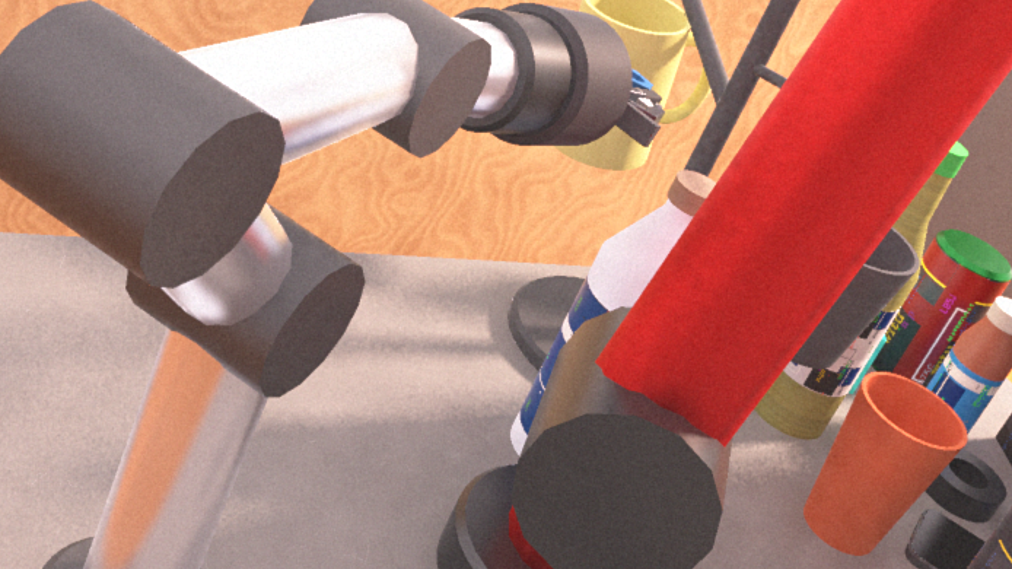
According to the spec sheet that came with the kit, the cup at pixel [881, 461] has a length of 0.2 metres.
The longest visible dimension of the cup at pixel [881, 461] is 0.2 metres.
